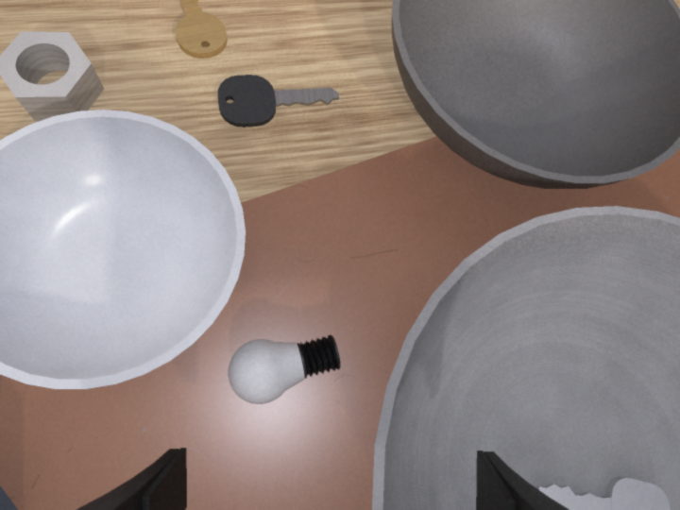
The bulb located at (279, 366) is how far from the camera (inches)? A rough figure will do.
about 7 in

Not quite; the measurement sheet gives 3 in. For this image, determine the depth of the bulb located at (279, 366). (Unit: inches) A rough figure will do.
3 in

